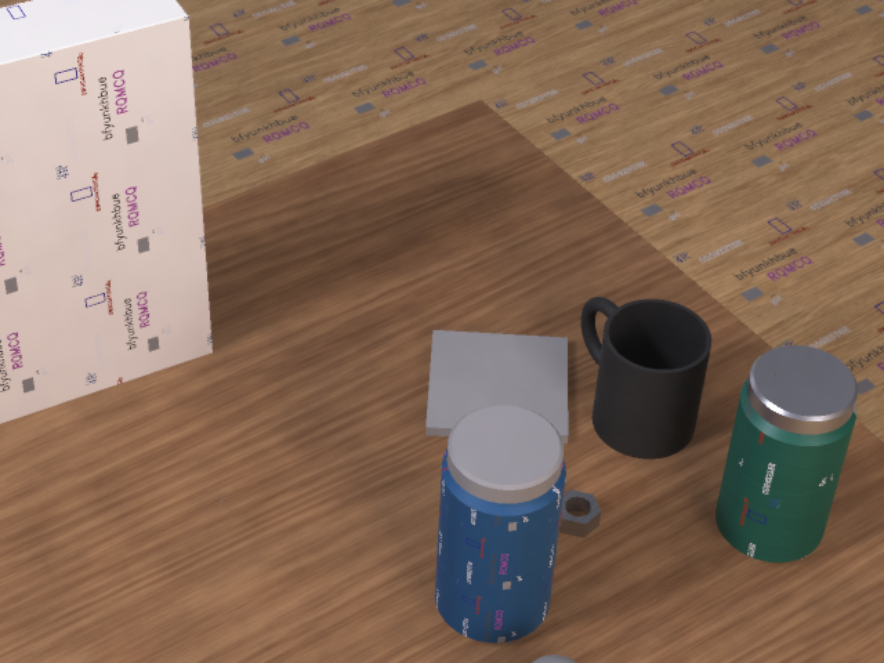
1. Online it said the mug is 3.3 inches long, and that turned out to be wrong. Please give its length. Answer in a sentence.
I'd put the mug at 4.1 inches.
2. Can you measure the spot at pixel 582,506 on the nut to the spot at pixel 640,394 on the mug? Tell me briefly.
About 3.2 inches apart.
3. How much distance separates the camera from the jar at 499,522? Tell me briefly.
Roughly 38.5 inches.
